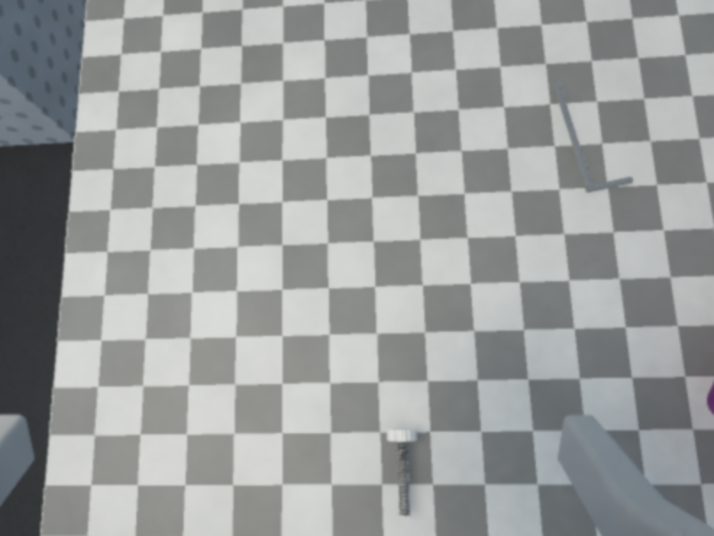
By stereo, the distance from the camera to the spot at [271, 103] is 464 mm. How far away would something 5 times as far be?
2320 mm

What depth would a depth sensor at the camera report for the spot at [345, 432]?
Around 405 mm

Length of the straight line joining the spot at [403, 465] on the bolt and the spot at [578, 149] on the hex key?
Around 257 mm

